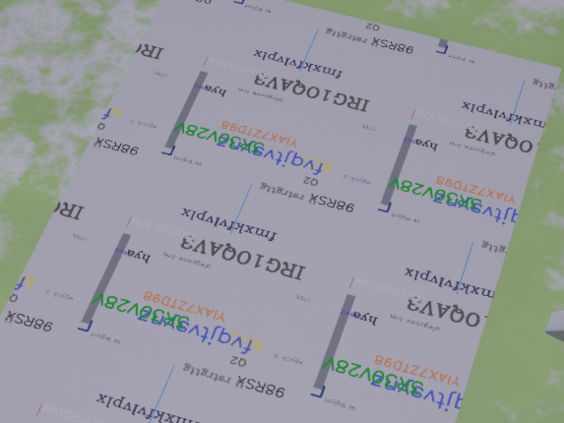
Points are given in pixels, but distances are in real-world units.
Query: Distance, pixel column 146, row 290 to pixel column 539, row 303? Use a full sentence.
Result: Pixel column 146, row 290 and pixel column 539, row 303 are 18 cm apart.
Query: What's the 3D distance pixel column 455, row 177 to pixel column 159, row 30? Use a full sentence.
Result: In the real scene, pixel column 455, row 177 and pixel column 159, row 30 are separated by 18 cm, point to point.
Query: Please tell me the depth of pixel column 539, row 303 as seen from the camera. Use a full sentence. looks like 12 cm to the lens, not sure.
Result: Pixel column 539, row 303 is at a depth of 81 cm.
